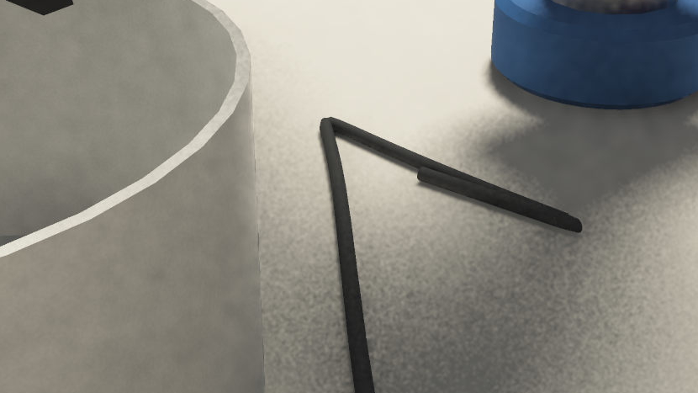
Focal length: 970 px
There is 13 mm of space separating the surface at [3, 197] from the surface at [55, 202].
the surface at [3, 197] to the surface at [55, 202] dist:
13 mm
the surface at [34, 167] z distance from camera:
238 mm
